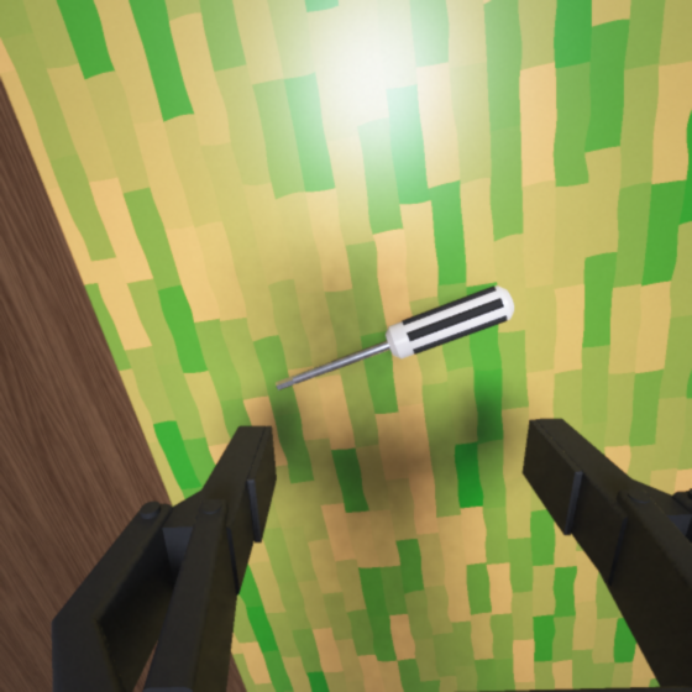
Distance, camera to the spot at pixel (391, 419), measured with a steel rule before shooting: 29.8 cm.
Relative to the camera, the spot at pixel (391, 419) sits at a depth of 29.8 cm.
